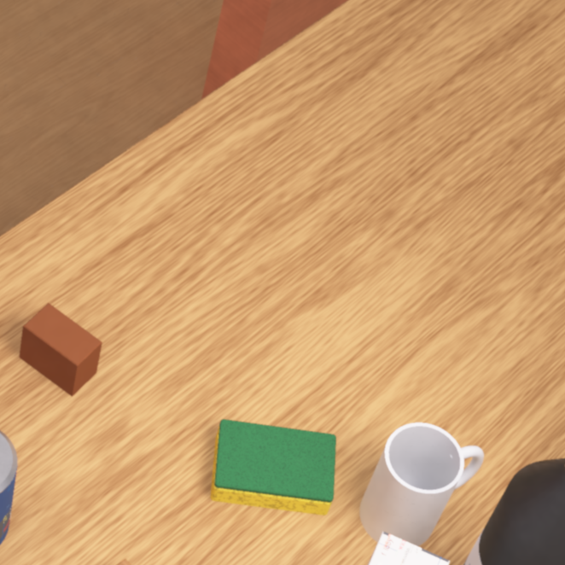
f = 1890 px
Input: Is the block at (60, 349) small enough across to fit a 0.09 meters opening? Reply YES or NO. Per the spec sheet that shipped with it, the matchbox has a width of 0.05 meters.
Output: YES
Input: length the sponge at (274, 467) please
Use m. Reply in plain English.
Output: The longest visible dimension of the sponge at (274, 467) is 0.11 meters.
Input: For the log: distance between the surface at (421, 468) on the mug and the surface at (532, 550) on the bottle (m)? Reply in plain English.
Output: Measured point to point, the surface at (421, 468) on the mug and the surface at (532, 550) on the bottle are 0.26 meters apart.
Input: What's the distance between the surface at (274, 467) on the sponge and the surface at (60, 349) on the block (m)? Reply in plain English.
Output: Straight-line distance, the surface at (274, 467) on the sponge to the surface at (60, 349) on the block: 0.21 meters.
